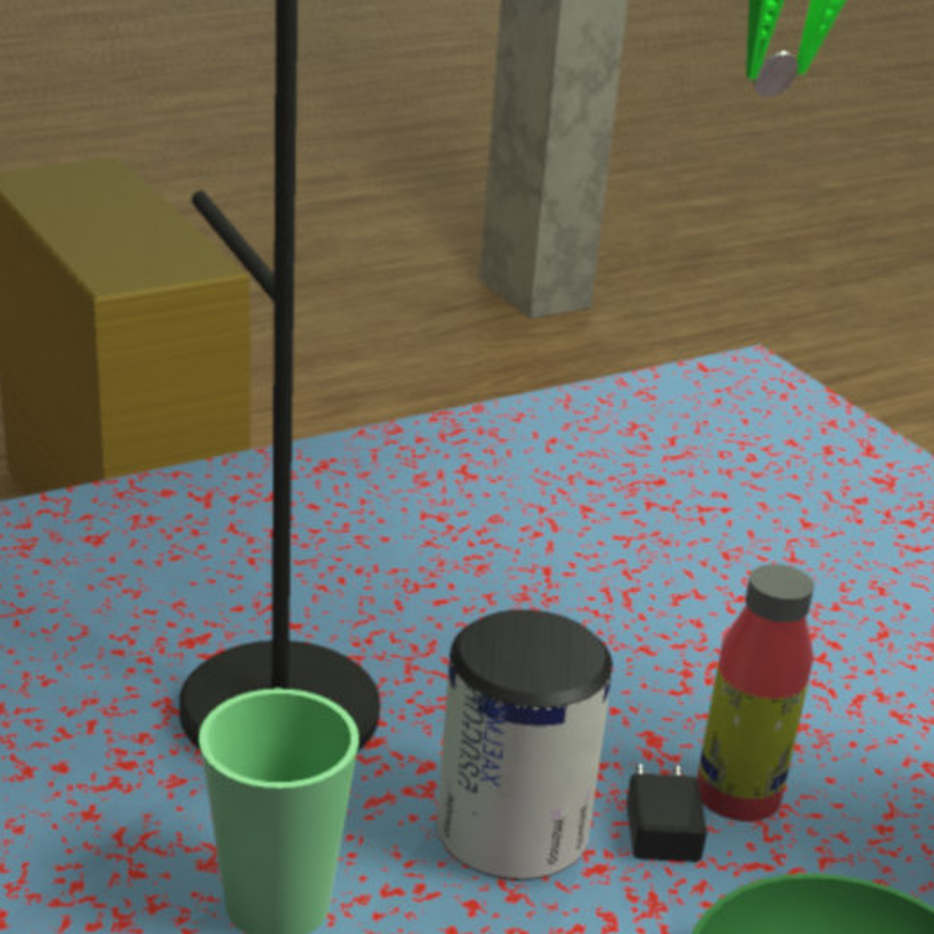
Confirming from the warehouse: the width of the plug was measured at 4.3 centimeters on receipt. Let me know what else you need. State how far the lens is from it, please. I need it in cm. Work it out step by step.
Real size = 4.3 cm (as stated)
Opposite edges: (627, 812), (702, 815)
Size in pixels = √((702 - 627)² + (815 - 812)²) = 75 px
Focal length ≈ 1710 px
Distance = focal length · real size / size in pixels = 1710 · 4.3 / 75 = 98.0 cm
